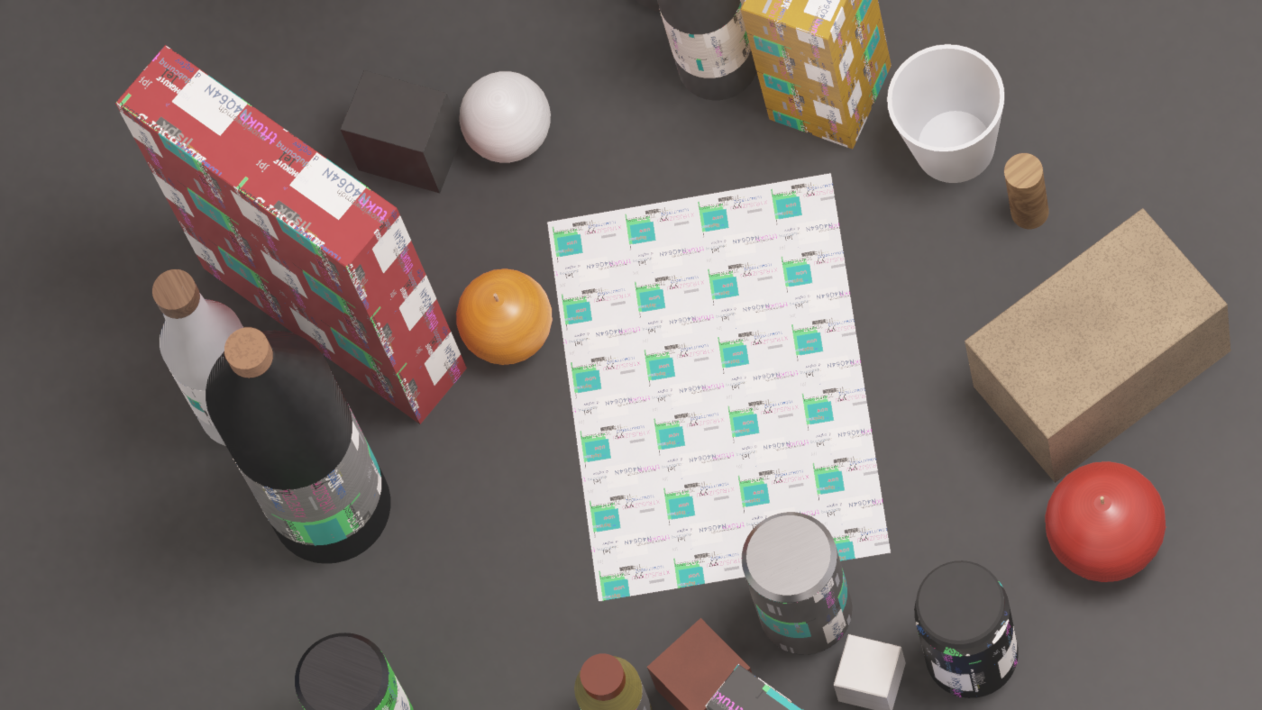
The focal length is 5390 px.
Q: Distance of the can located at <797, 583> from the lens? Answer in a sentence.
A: The depth of the can located at <797, 583> is 12.1 ft.
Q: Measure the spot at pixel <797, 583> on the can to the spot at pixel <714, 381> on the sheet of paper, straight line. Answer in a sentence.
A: The Euclidean distance from the spot at pixel <797, 583> on the can to the spot at pixel <714, 381> on the sheet of paper measures 0.8 ft.
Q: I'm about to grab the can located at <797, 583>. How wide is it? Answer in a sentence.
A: The physical width of the can located at <797, 583> comes out to 0.2 ft.
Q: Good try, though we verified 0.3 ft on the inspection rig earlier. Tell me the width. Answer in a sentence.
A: The true width of the can located at <797, 583> is 0.3 ft.
